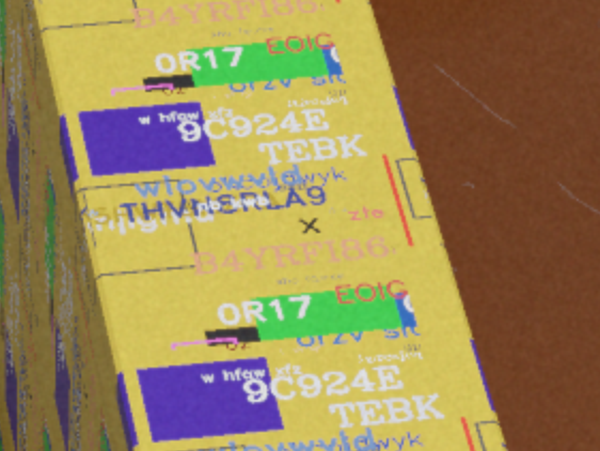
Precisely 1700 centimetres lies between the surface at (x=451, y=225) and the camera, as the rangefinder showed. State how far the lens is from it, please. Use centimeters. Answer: Roughly 94.2 centimetres. The 1700 centimetres figure must have the wrong number or unit.
